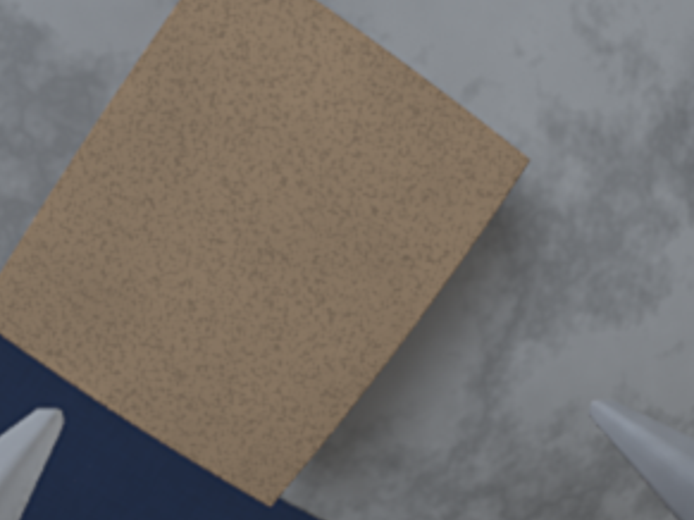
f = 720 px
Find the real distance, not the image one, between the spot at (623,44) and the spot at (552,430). ~6.7 inches
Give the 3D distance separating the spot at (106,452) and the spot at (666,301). ~31.5 inches
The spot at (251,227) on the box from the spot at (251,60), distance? ~1.9 inches
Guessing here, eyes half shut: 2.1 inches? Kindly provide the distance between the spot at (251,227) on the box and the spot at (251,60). ~1.9 inches
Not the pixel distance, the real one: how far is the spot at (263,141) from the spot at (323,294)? ~2 inches
